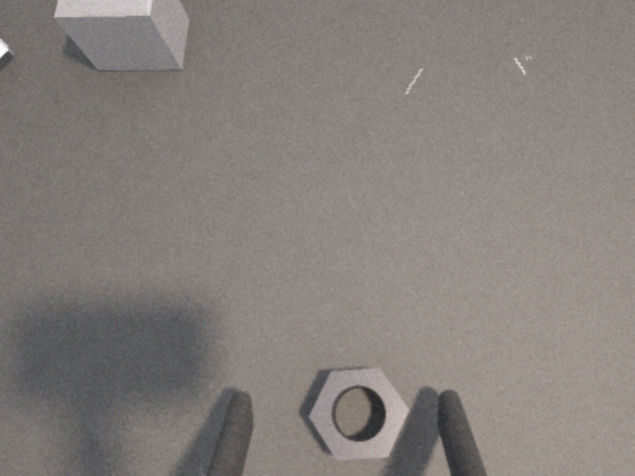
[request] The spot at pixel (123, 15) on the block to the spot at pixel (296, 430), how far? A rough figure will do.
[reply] ~0.15 metres
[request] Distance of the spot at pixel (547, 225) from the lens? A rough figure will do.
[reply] ~0.19 metres
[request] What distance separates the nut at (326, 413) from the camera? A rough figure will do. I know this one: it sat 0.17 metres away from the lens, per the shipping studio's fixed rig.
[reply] 0.17 metres
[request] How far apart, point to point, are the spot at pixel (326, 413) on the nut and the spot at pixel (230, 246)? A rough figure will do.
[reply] ~0.07 metres
